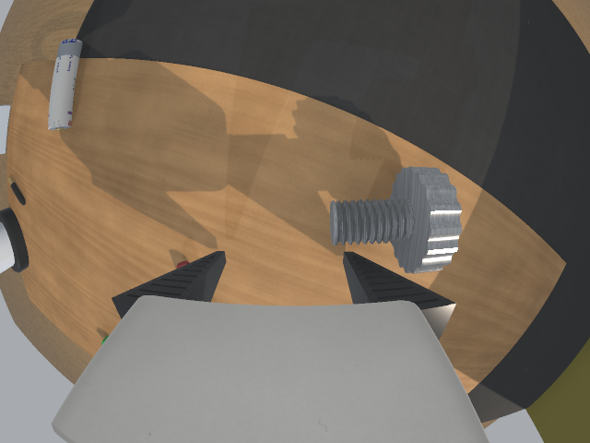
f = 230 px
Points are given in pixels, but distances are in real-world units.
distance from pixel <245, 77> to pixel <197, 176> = 0.06 metres.
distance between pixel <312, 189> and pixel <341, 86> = 0.056 metres.
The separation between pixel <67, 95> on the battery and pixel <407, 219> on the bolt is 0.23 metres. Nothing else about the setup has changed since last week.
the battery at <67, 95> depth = 0.093 metres.
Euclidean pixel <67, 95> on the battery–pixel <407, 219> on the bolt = 0.23 metres.
